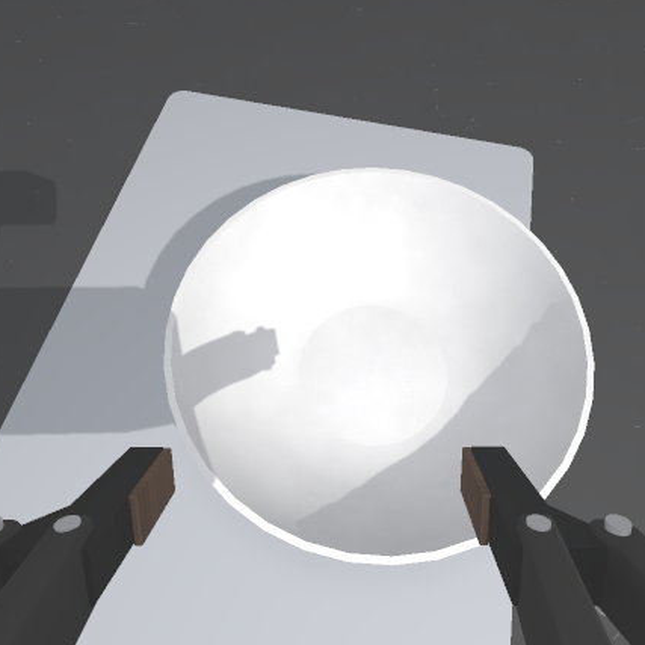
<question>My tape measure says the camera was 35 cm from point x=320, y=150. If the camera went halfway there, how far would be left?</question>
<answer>17.5 cm</answer>
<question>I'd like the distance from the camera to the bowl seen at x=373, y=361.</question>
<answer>about 27.8 cm</answer>
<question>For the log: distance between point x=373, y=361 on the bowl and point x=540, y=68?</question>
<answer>about 27.9 cm</answer>
